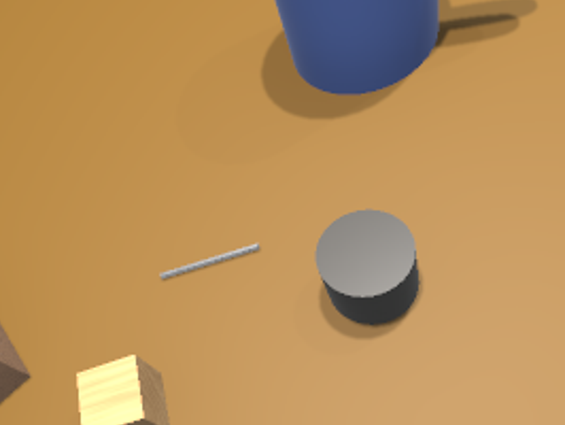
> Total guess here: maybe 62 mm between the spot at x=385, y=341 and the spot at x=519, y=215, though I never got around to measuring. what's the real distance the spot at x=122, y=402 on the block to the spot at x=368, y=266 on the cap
approx. 104 mm
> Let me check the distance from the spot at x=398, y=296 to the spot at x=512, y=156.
approx. 83 mm
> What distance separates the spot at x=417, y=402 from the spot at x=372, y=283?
approx. 46 mm
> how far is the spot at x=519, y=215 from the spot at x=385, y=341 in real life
approx. 71 mm
